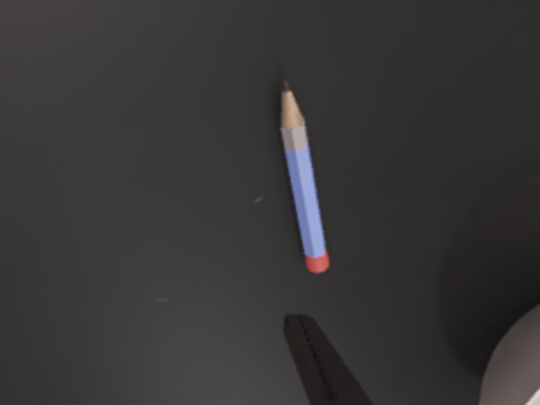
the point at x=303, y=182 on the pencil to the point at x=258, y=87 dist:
4.2 centimetres
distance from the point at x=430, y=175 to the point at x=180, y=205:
10.4 centimetres
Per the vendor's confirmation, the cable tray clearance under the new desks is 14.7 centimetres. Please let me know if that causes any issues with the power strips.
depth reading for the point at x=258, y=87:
26.2 centimetres
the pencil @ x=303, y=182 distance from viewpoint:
28.6 centimetres
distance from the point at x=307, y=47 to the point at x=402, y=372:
19.5 centimetres
